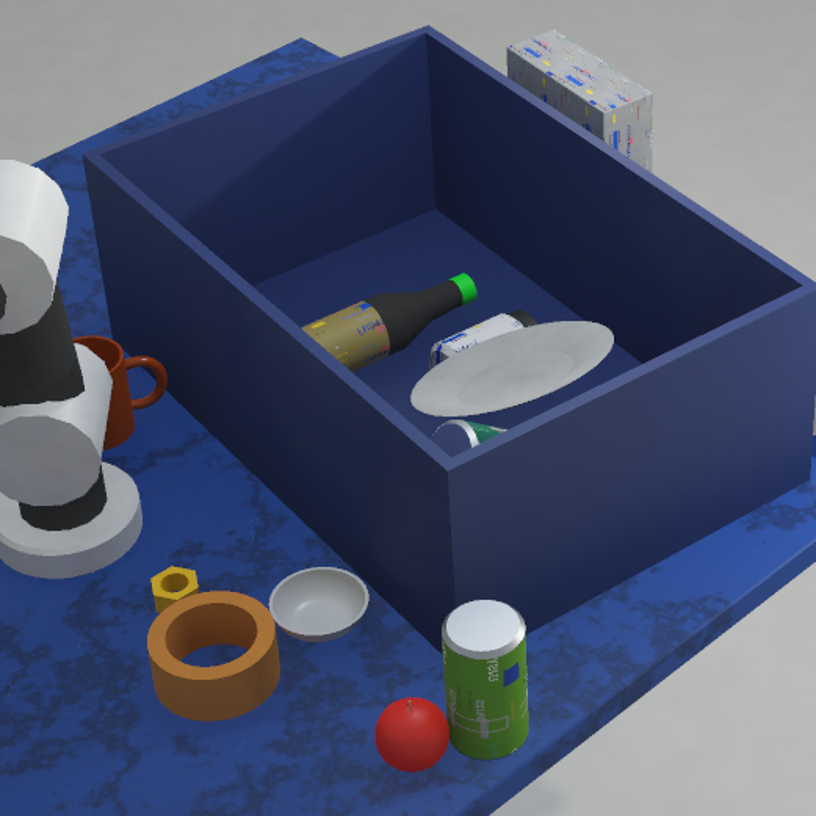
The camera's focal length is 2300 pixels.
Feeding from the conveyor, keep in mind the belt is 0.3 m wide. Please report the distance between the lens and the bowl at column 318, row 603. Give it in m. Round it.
2 m
